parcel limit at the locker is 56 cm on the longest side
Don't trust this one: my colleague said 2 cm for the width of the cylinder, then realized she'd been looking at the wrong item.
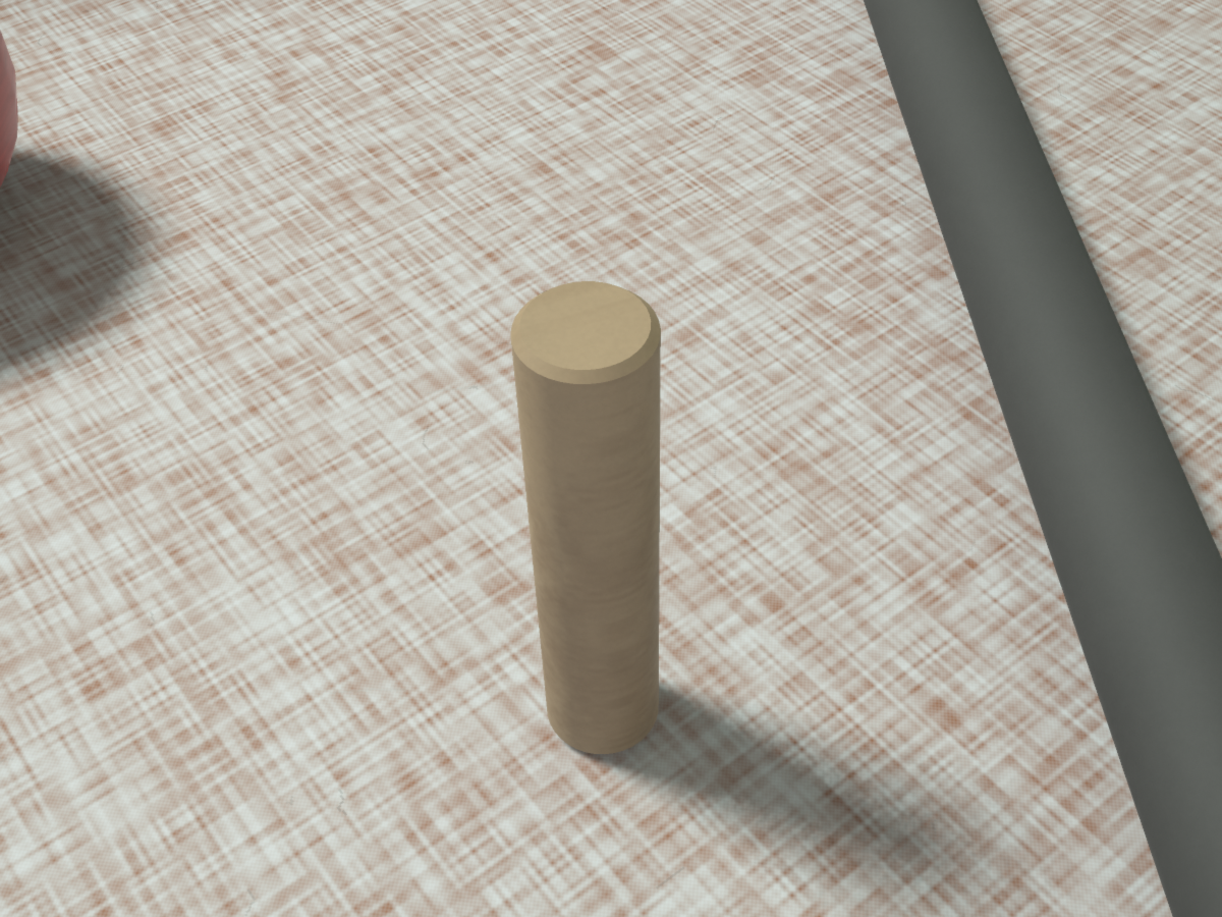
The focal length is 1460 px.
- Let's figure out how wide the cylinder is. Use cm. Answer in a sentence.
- That'd be about 1.7 cm.
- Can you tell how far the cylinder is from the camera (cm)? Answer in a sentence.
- It's 18.7 cm away.
